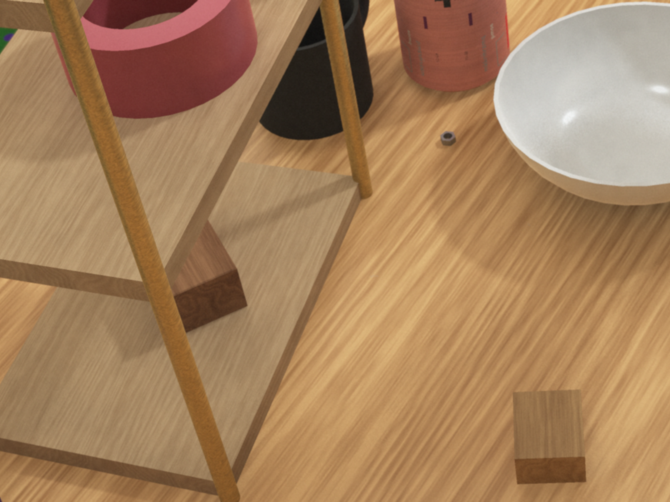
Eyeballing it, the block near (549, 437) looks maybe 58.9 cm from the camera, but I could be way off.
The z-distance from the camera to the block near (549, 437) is 83.9 cm.
